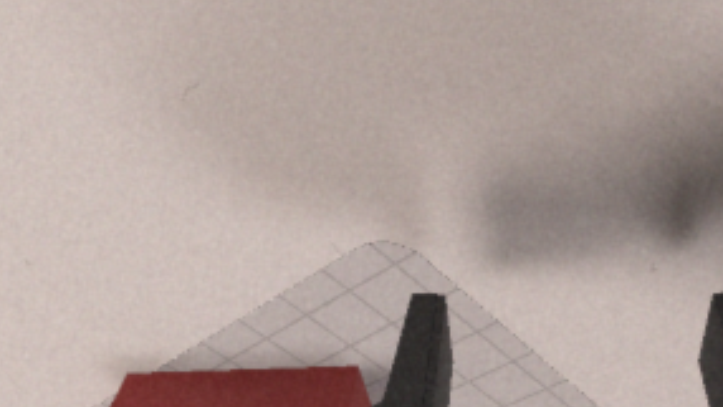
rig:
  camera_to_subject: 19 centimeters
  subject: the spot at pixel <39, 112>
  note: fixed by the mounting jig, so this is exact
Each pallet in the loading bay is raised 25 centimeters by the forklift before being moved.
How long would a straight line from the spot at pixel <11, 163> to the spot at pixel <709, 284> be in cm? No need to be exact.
19 centimeters
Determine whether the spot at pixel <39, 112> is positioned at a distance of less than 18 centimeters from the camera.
no
